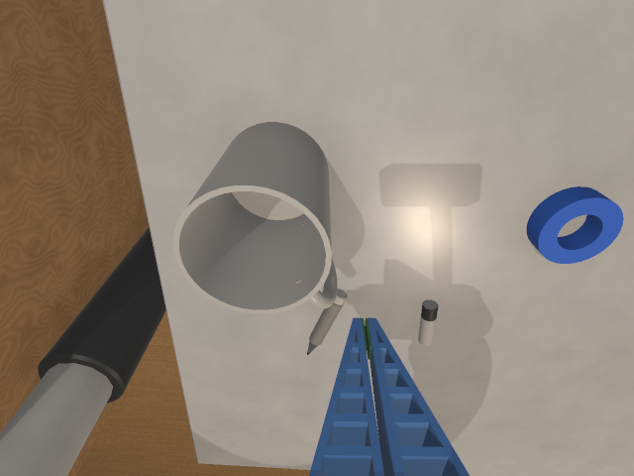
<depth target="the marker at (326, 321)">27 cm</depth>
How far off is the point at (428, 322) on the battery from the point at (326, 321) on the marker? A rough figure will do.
around 8 cm

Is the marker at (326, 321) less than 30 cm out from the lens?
yes

